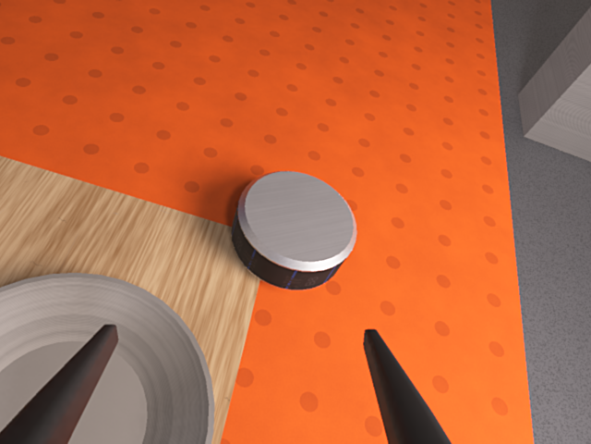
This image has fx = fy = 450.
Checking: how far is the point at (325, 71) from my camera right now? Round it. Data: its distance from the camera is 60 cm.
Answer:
60 cm
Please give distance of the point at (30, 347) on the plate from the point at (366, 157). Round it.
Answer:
38 cm
